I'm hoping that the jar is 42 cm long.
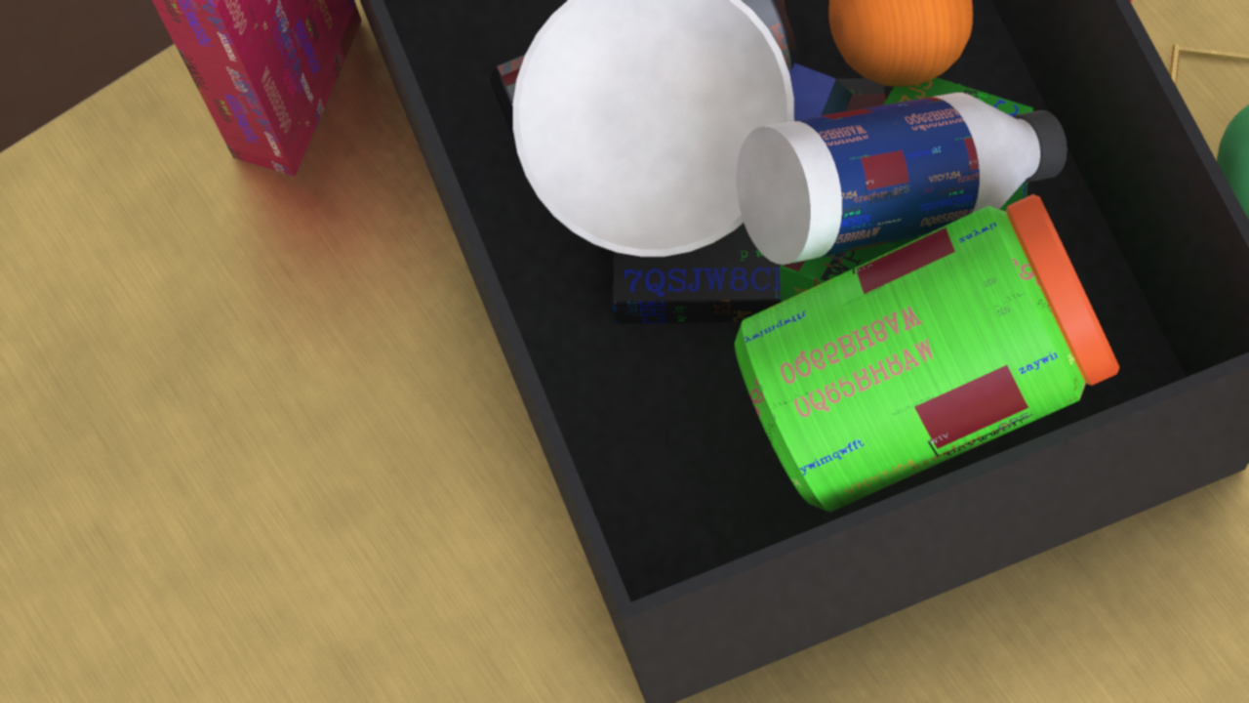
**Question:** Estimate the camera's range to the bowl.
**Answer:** Around 110.6 cm

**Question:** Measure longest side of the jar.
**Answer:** Around 13.5 cm

